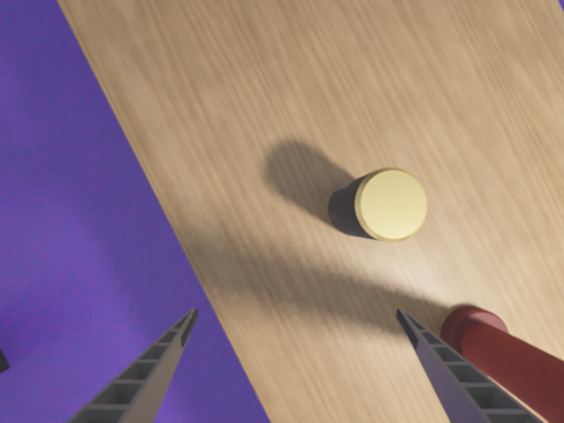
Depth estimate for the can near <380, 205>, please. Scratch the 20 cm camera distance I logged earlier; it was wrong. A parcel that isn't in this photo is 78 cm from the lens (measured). Approx. 25 cm
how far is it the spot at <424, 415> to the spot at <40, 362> Approx. 122 cm
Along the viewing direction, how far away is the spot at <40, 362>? Approx. 92 cm
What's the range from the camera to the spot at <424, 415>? Approx. 36 cm
